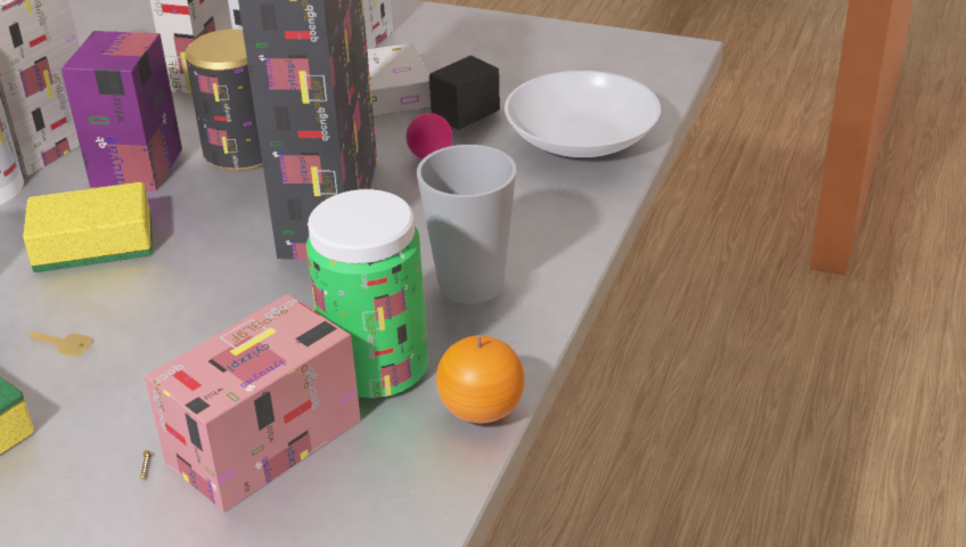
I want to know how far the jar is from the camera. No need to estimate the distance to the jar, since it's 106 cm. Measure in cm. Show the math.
Depth ≈ 106.0 cm, as given
Answer: 106.0 cm
